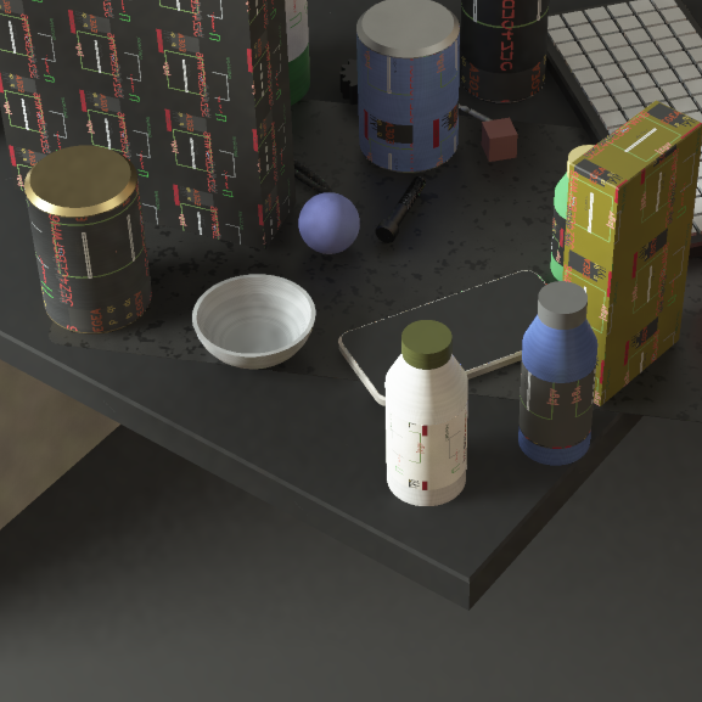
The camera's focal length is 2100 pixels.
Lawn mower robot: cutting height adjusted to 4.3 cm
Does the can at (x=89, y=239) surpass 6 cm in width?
Yes.
